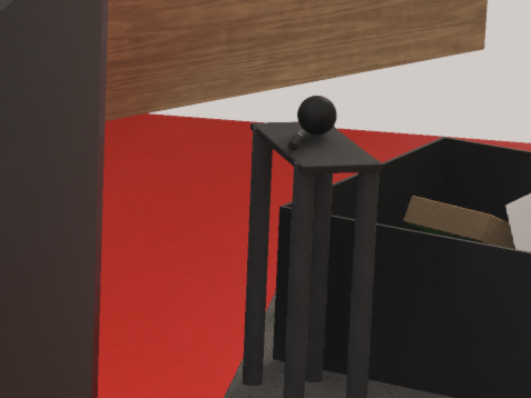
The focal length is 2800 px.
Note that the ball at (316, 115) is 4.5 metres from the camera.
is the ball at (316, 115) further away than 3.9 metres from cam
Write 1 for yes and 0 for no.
1
